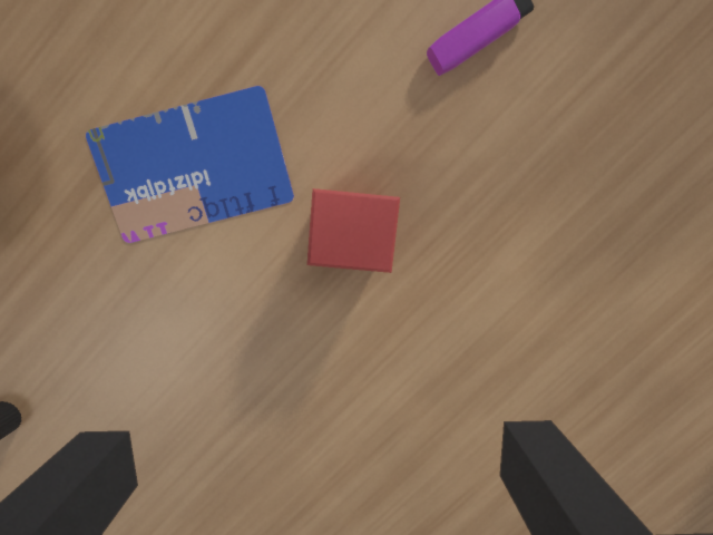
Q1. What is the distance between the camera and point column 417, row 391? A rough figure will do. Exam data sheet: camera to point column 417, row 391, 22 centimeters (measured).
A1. The answer is 22 centimeters.

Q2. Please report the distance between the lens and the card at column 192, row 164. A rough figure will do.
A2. 19 centimeters.

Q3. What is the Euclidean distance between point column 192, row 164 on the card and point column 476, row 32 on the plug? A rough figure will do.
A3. 16 centimeters

